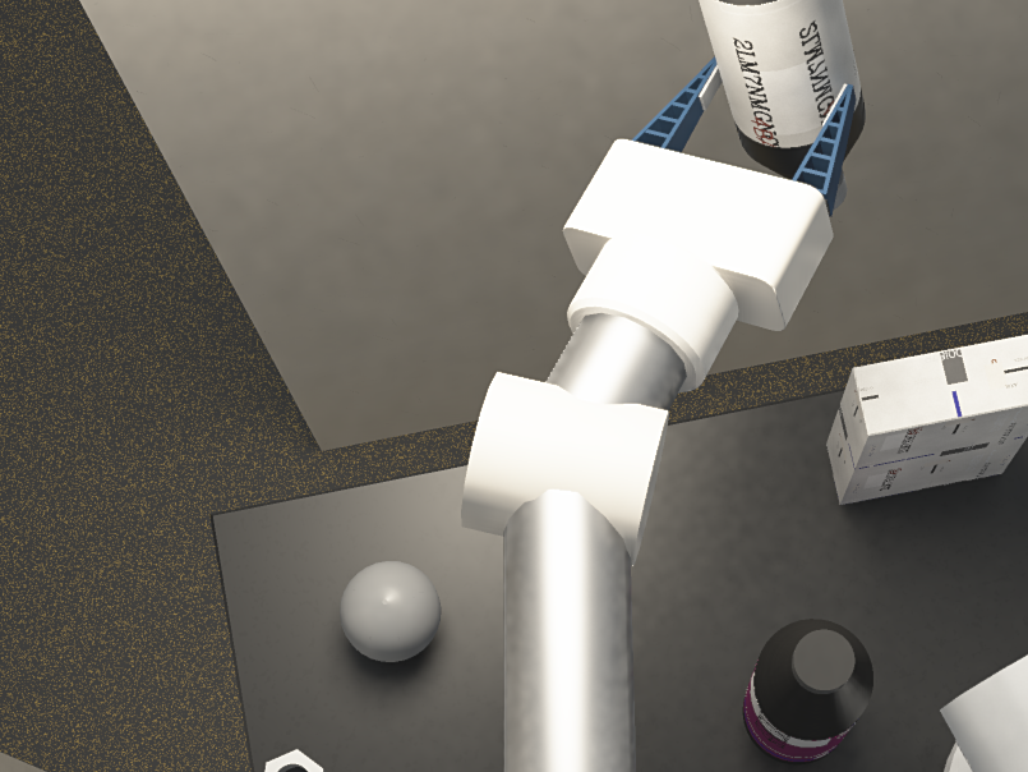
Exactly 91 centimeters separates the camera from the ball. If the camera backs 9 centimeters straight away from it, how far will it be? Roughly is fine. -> 100 centimeters
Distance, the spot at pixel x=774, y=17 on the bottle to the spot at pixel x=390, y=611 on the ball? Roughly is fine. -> 30 centimeters
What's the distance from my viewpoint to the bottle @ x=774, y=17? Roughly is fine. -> 78 centimeters
